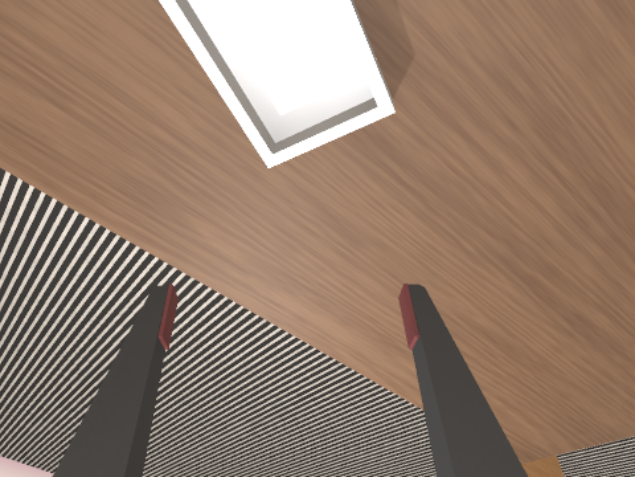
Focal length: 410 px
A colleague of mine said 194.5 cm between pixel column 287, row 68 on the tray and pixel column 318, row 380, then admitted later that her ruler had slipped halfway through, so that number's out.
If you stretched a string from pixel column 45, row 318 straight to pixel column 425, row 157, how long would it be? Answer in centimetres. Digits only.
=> 228.3
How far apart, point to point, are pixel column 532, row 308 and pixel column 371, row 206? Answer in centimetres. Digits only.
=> 17
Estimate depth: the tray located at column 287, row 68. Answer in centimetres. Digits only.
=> 22.9
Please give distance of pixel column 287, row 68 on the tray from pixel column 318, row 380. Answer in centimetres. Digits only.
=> 215
